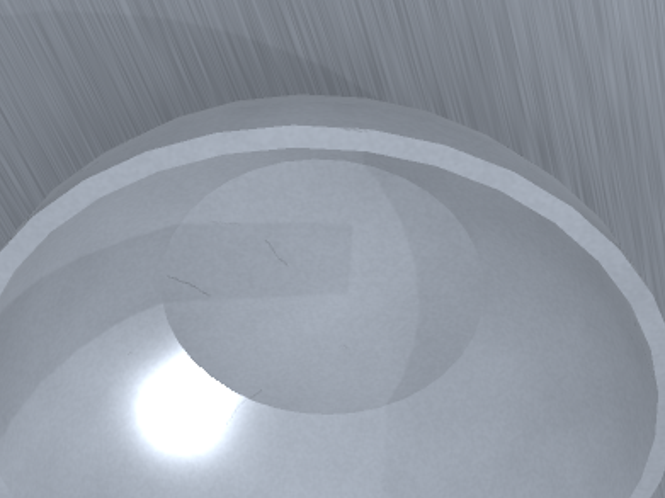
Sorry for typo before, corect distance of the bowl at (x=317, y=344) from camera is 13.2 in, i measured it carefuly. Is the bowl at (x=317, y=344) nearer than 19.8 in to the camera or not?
yes

